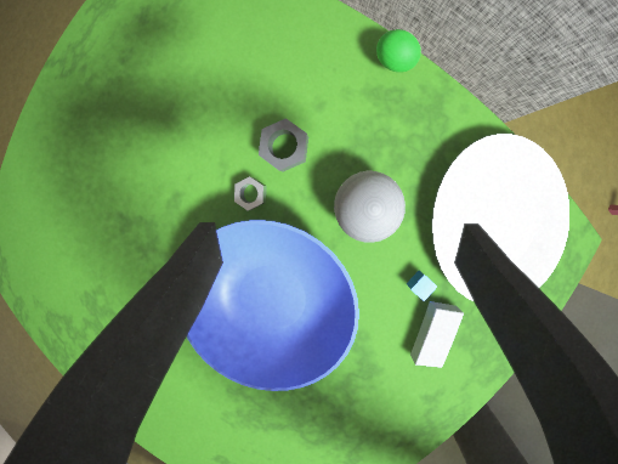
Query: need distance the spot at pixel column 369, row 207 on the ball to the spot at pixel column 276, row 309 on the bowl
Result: 136 millimeters
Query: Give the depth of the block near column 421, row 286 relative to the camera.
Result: 252 millimeters
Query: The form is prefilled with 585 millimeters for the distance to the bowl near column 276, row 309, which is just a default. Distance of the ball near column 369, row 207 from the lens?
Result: 208 millimeters
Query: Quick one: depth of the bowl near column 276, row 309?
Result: 279 millimeters
